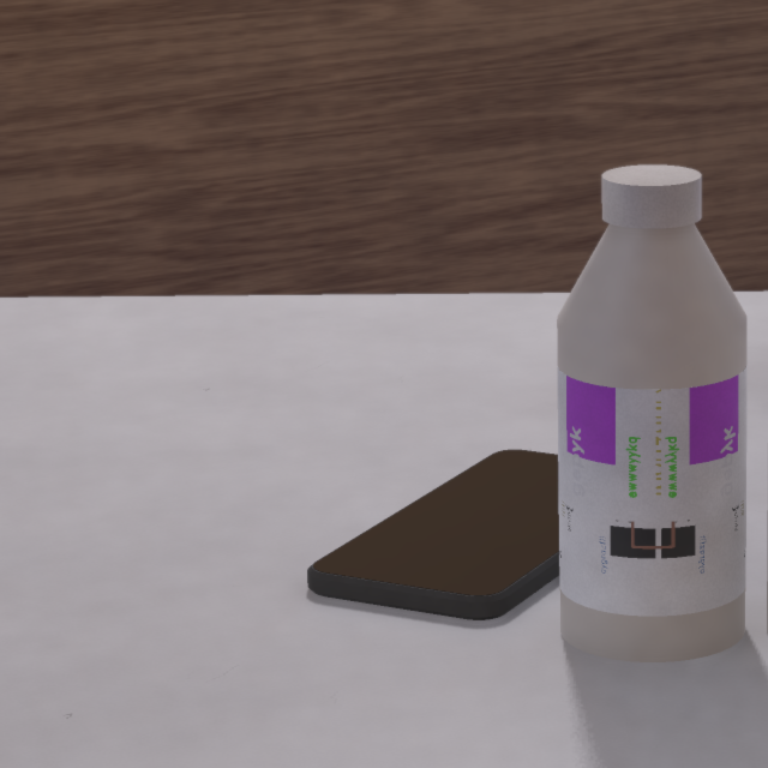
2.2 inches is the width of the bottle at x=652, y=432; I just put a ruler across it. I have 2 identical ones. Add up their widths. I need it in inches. 4.4
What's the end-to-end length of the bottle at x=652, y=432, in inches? 5.9
